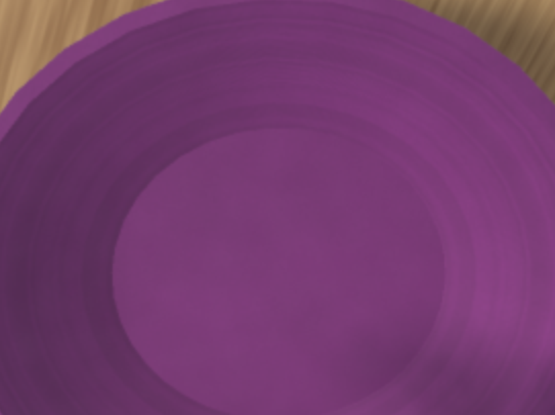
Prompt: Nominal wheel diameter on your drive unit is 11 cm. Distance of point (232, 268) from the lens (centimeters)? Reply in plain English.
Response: Looks like 17.4 centimeters.

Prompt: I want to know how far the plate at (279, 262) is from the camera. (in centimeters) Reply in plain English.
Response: The depth is 17.3 centimeters.

